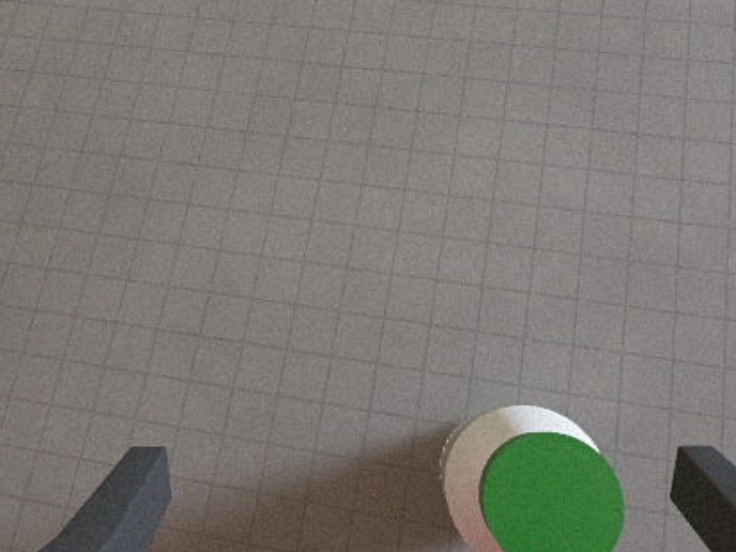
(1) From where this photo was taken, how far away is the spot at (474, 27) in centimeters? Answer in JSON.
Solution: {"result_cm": 29.5}
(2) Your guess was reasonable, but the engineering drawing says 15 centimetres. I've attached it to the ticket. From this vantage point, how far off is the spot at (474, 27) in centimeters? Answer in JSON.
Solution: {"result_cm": 15}
